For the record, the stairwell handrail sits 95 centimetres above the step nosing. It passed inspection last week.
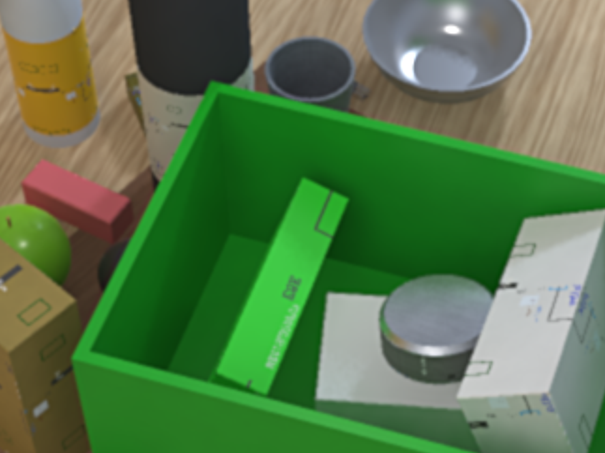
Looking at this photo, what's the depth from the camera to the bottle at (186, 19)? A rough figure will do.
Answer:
121 centimetres
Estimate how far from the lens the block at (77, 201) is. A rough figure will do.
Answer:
137 centimetres
